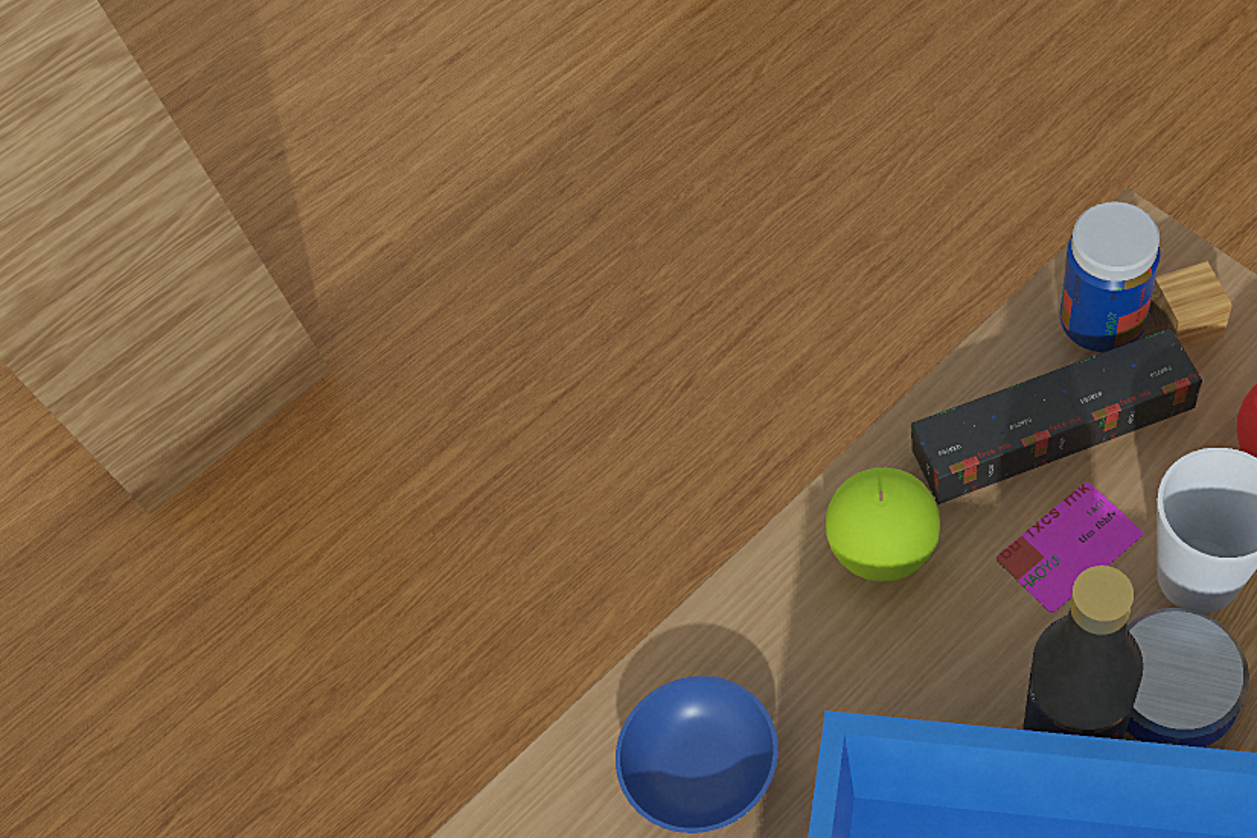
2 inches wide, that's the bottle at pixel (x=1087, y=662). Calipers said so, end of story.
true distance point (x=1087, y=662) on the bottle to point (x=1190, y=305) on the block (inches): 13
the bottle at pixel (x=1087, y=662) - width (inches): 2
